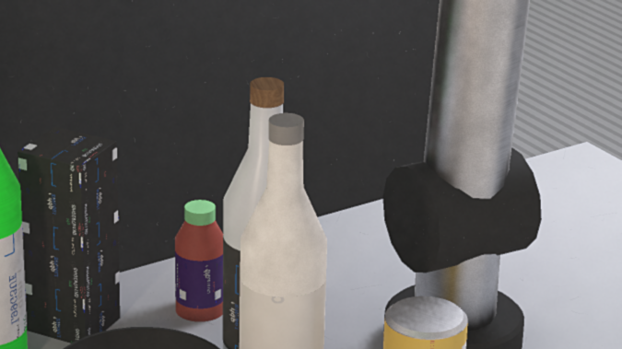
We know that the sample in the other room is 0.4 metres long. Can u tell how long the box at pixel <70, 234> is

Looks like 0.21 metres.

